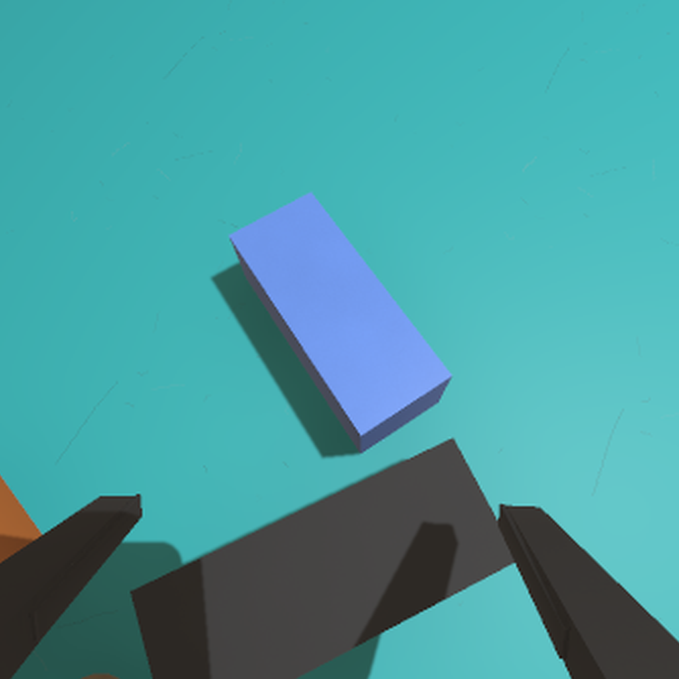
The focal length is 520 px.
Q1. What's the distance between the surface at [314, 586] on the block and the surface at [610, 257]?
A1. 0.173m

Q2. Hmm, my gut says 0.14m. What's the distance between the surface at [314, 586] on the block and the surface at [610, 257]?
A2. 0.173m

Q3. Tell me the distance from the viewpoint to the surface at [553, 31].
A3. 0.265m

